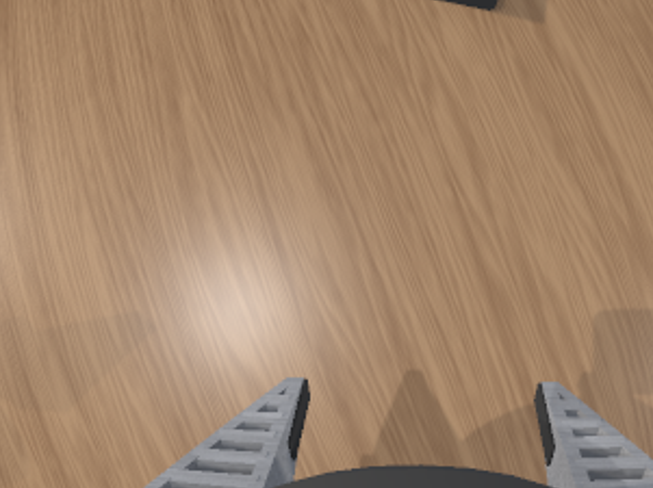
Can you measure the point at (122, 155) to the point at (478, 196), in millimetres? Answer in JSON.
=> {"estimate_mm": 171}
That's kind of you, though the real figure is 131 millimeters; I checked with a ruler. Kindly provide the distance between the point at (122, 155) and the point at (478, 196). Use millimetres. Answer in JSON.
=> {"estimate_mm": 131}
